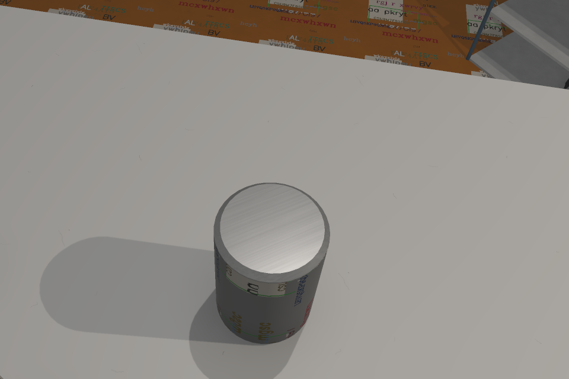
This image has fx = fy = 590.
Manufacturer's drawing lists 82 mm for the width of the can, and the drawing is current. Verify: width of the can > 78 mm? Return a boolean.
true
